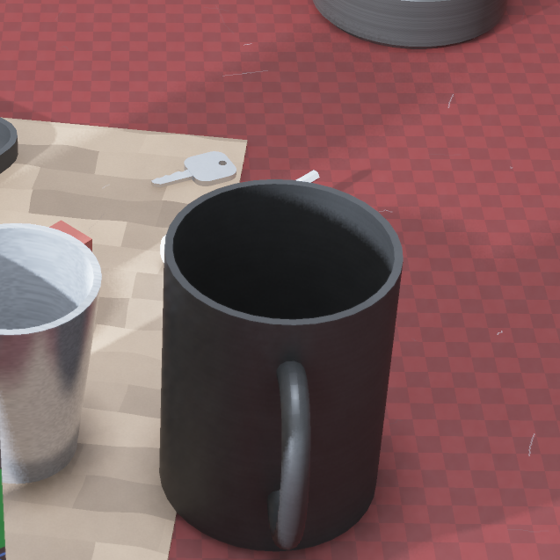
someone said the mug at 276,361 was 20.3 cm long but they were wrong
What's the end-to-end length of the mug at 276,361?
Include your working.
Depth ≈ 70.9 cm
Edge pixels: (248, 548), (292, 180)
Span in the image = sqrt((292 - 248)^2 + (548 - 180)^2) = 371 px
Focal length ≈ 1890 px
Physical span = depth * span in the image / focal length = 70.9 * 371 / 1890 = 13.9 cm
